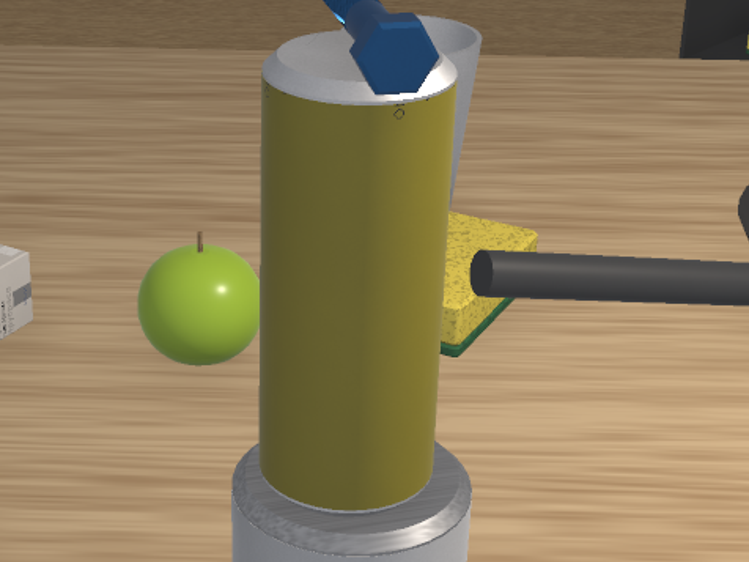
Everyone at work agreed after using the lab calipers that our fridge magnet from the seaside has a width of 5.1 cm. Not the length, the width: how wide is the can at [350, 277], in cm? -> 5.2 cm.
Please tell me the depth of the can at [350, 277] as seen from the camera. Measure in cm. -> 42.5 cm.
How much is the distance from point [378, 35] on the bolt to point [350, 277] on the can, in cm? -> 7.1 cm.
